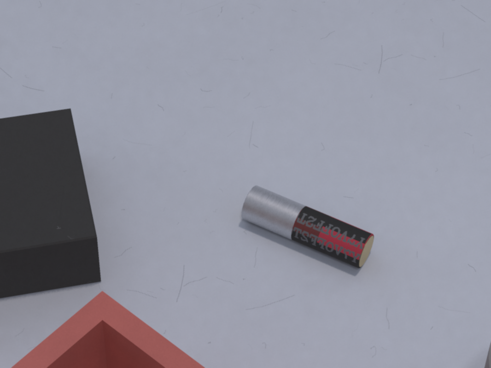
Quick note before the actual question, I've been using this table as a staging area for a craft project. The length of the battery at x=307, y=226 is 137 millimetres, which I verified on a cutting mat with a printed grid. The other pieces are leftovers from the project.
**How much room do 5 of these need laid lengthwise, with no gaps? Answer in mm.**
685 millimetres.

